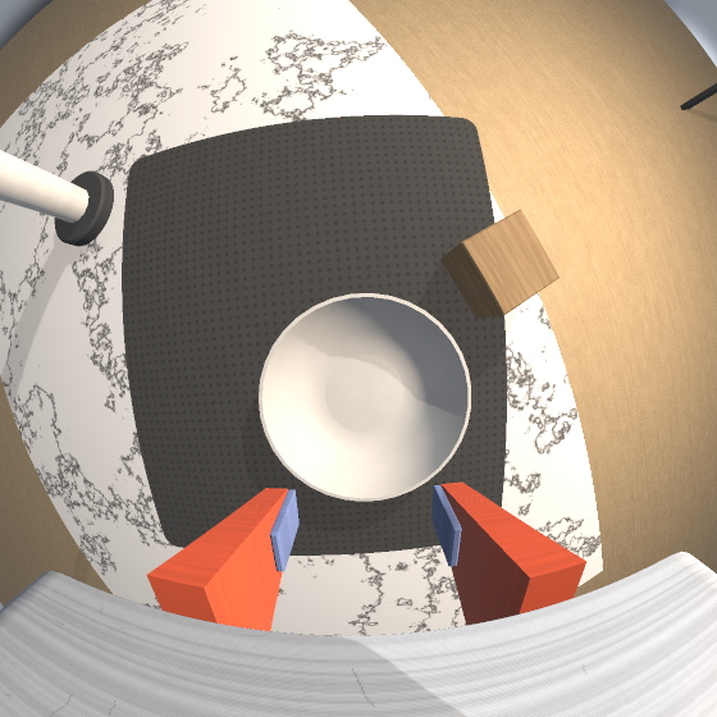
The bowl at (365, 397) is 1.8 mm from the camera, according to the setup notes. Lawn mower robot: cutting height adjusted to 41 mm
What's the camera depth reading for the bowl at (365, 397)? Roughly 299 mm. The 1.8 mm figure must have the wrong number or unit.
